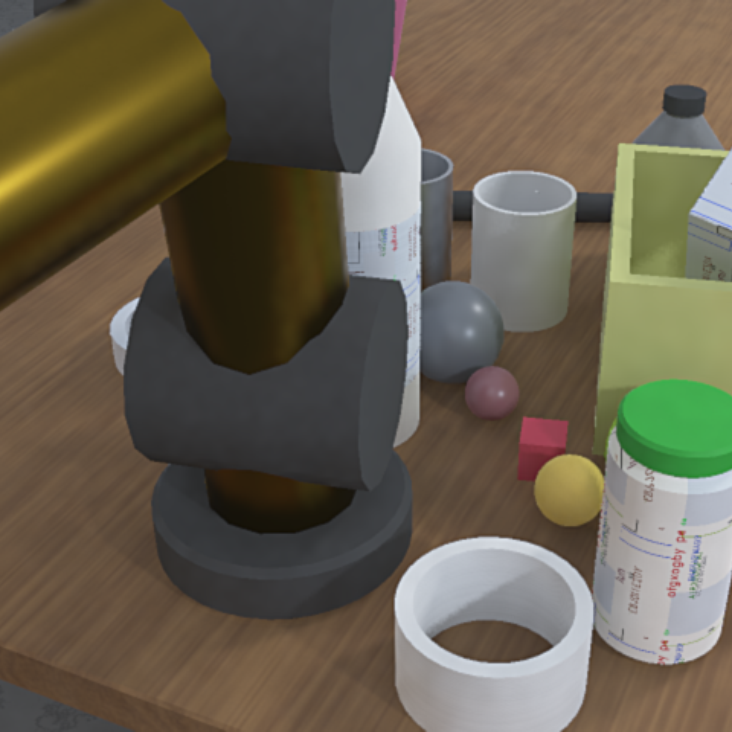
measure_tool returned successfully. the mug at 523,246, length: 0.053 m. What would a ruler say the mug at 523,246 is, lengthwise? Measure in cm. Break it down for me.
Real size = 5.3 cm (your figure)
There's nothing to calculate: the length is 5.3 cm.
